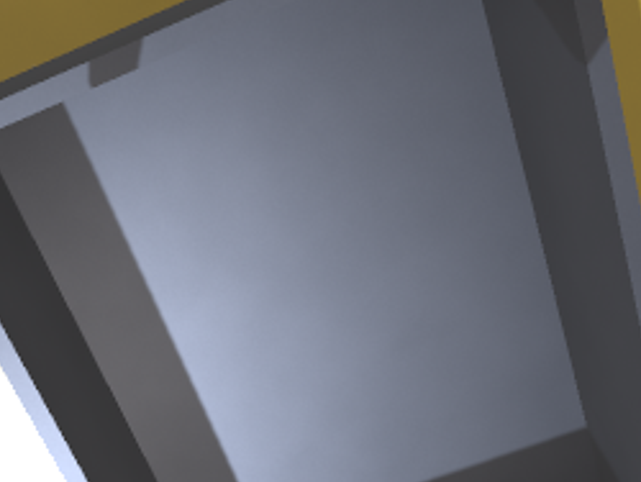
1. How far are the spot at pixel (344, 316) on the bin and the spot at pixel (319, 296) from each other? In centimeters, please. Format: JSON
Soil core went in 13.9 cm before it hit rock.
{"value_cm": 1}
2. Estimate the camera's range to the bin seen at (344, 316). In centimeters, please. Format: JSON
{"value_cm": 25.2}
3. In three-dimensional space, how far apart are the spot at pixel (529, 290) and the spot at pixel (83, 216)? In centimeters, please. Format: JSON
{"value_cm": 12.9}
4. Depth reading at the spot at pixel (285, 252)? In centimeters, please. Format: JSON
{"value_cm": 24.3}
